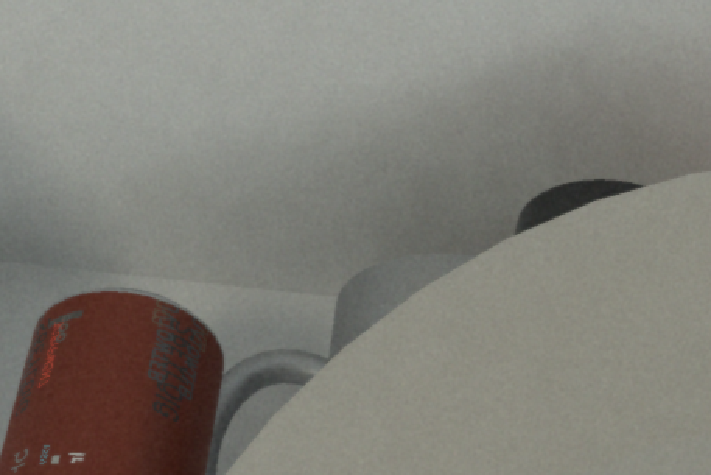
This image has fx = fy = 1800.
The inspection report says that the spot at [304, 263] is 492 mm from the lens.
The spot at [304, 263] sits 492 mm from the camera.
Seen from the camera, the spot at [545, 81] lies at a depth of 415 mm.
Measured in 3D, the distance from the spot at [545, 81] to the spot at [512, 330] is 82 mm.
